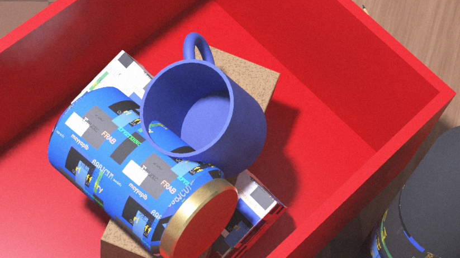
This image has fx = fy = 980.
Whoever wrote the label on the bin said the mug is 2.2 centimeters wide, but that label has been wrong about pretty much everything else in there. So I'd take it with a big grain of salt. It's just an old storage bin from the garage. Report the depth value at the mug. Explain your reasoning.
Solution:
True span ~ 11.5 cm
Edges: (160, 70), (243, 170)
Apparent span = sqrt((243 - 160)**2 + (170 - 70)**2) = 130 px
Depth = focal length * true span / apparent span = 980 * 11.5 / 130 = 86.7 cm
